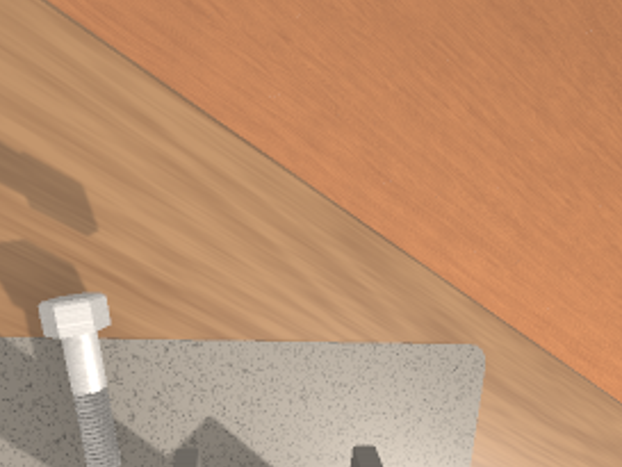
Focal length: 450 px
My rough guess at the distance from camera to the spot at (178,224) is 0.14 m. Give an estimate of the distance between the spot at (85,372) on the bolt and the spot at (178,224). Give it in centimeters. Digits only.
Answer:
6.3
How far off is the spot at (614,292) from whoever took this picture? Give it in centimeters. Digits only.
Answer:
141
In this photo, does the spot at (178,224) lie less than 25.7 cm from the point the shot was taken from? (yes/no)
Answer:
yes
